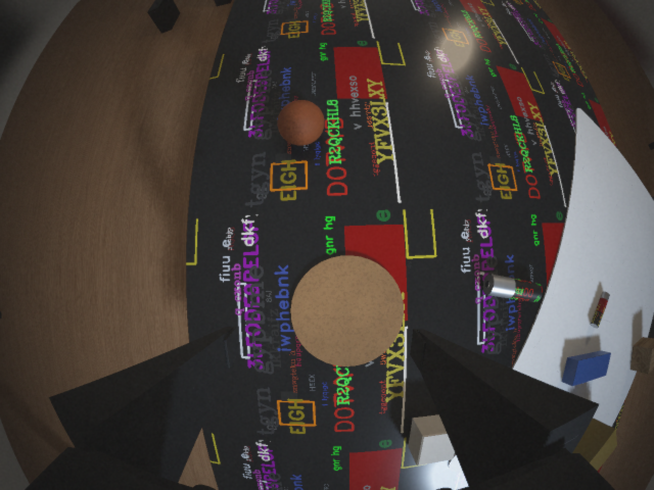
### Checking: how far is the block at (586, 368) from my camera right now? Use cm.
19.3 cm

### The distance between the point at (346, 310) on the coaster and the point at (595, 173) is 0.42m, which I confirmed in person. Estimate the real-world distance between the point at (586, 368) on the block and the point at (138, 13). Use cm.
318.4 cm

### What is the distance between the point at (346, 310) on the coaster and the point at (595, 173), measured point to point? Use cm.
42 cm

